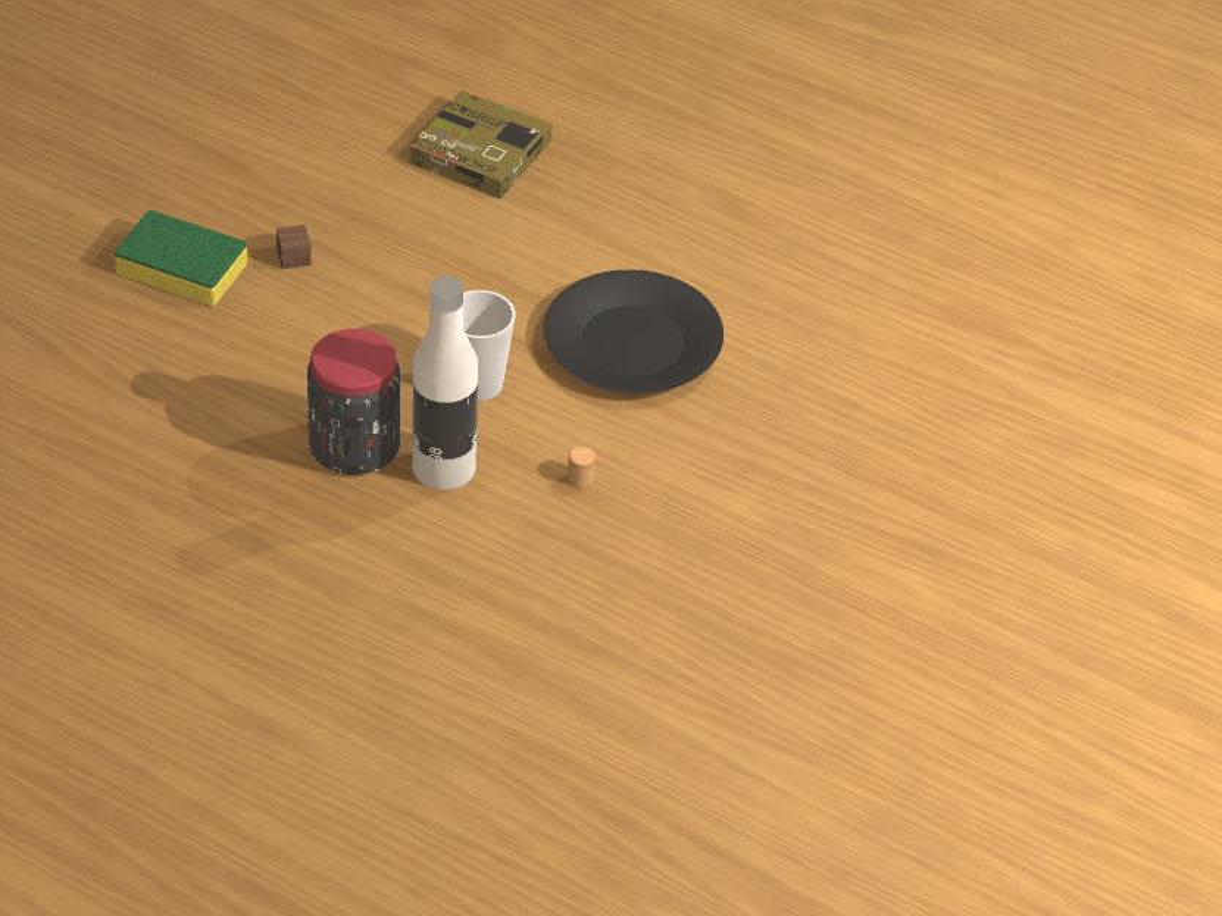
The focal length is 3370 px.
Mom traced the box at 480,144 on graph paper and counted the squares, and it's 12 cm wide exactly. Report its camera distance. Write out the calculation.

True size ~ 12.0 cm (your figure)
Opposite edges: (430, 124), (531, 163)
Size in pixels = sqrt((531 - 430)**2 + (163 - 124)**2) = 108 px
Distance = focal length * true size / size in pixels = 3370 * 12.0 / 108 = 374.4 cm
